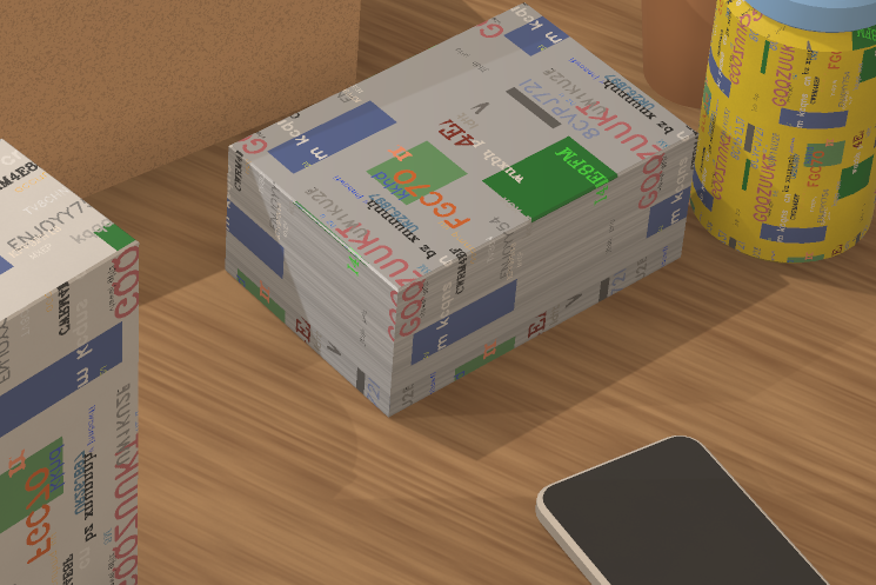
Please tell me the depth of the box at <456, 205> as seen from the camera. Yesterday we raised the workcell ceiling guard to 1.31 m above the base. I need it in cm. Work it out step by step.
True span ≈ 11.6 cm
Endpoints: (389, 69), (534, 335)
Span in the image = √((534 − 389)² + (335 − 69)²) = 303 px
Focal length ≈ 3340 px
Depth = focal length × true span ÷ span in the image = 3340 × 11.6 ÷ 303 = 127.9 cm
